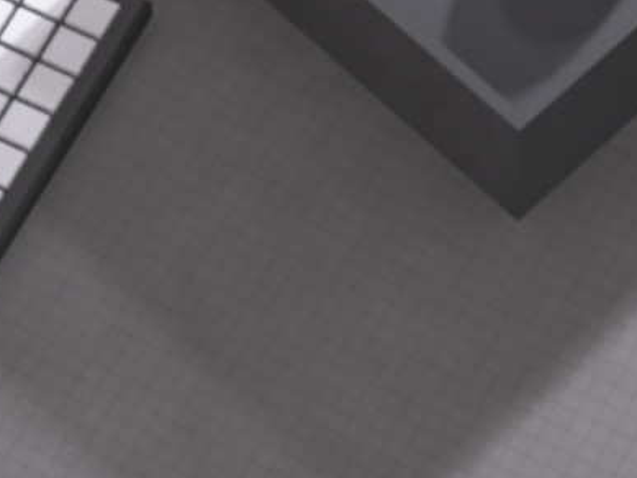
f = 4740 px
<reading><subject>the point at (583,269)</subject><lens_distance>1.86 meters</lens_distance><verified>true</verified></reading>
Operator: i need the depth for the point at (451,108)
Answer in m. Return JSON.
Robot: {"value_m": 1.84}
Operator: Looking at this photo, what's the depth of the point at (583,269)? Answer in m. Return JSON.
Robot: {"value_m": 1.86}
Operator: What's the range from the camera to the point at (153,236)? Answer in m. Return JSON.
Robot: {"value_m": 1.87}
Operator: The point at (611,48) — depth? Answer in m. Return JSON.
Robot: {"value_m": 1.82}
